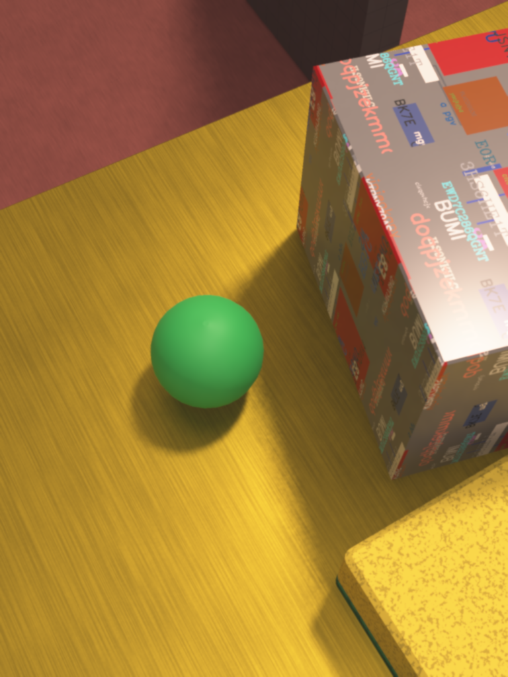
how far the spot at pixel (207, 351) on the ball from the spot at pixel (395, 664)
About 114 millimeters.
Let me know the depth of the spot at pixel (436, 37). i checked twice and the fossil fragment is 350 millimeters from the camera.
About 427 millimeters.
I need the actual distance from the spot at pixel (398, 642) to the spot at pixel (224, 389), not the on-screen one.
About 98 millimeters.
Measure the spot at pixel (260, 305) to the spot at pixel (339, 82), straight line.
About 97 millimeters.
